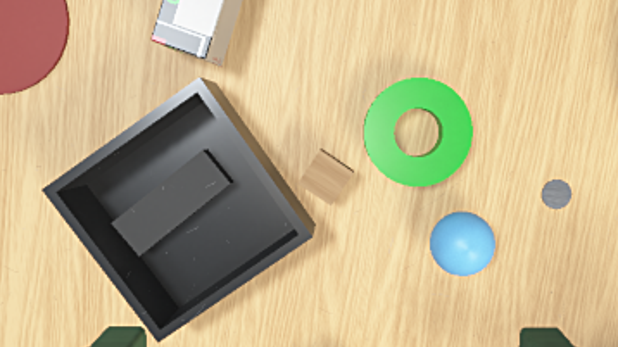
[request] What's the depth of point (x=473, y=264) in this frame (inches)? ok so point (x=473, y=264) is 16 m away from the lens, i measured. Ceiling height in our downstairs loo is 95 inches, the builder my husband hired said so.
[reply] About 16 inches, going by the photo. Is 16 m a typo?
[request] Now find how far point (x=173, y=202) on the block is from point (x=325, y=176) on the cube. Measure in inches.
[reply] Roughly 4 inches.
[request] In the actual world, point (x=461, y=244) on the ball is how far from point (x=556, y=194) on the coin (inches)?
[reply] Roughly 3 inches.
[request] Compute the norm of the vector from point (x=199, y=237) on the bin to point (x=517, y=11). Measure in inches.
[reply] Roughly 10 inches.
